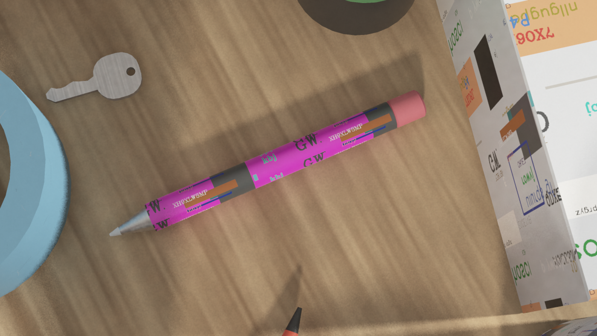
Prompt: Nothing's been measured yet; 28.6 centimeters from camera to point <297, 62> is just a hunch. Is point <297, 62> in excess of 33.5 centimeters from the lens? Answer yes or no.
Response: Yes.

